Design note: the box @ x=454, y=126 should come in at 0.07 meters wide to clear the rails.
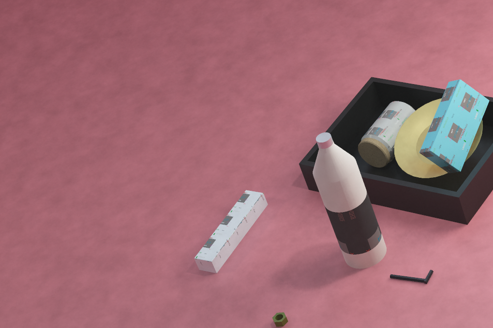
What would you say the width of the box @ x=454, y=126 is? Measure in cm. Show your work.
Distance from the camera ≈ 347.4 cm
Edge pixels: (434, 117), (475, 134)
Apparent span = √((475 − 434)² + (134 − 117)²) = 44 px
Focal length ≈ 1700 px
Physical span = distance from the camera × apparent span ÷ focal length = 347.4 × 44 ÷ 1700 = 9.0 cm
